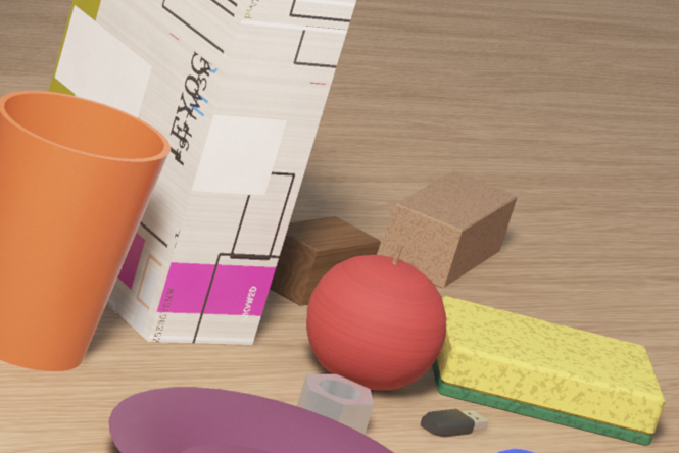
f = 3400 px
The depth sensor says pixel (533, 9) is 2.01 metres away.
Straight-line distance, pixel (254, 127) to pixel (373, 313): 0.09 metres.
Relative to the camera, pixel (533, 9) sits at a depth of 2.01 metres.
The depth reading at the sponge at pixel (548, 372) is 1.37 metres.
